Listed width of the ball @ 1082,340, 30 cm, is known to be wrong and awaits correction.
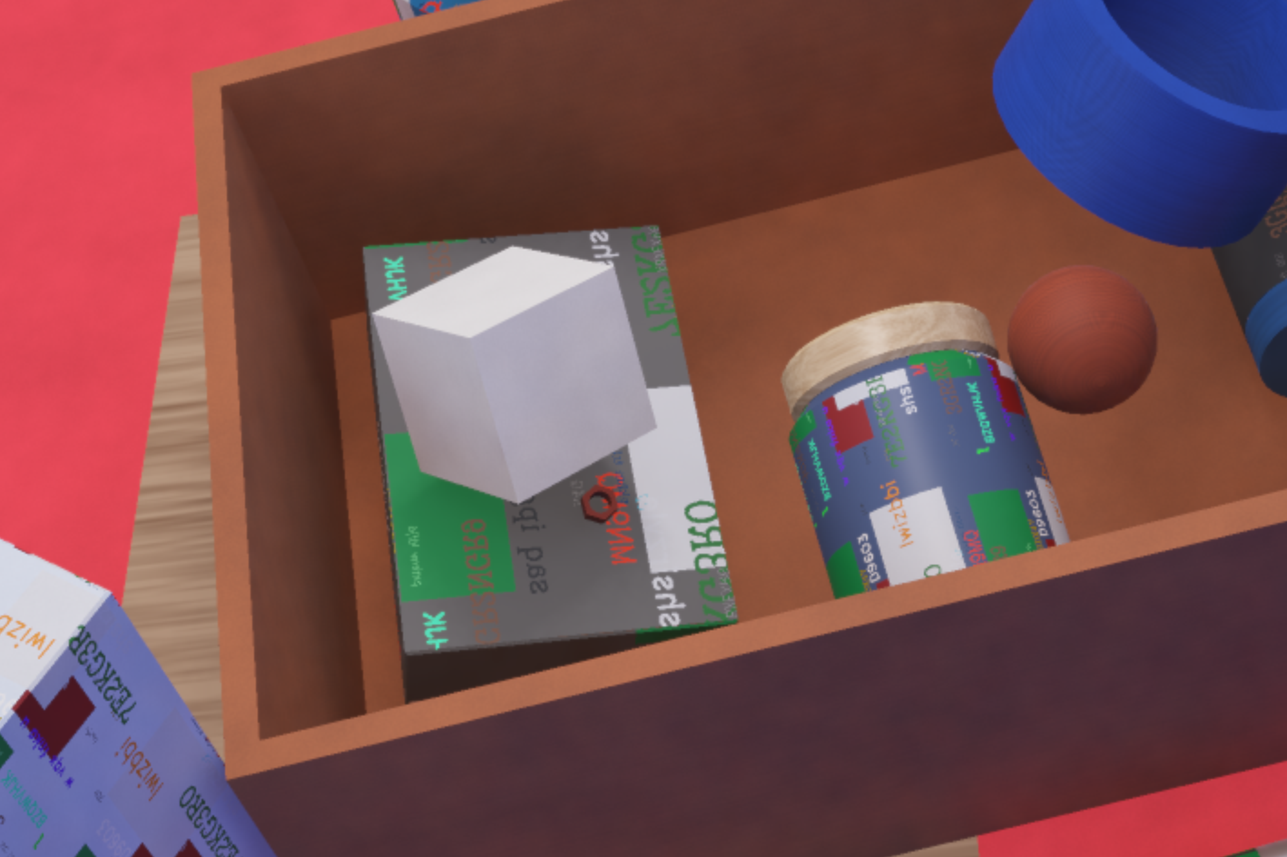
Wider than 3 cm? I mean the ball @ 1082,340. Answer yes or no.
Yes.
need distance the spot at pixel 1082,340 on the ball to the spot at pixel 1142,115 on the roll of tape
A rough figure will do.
Approximately 7 cm.
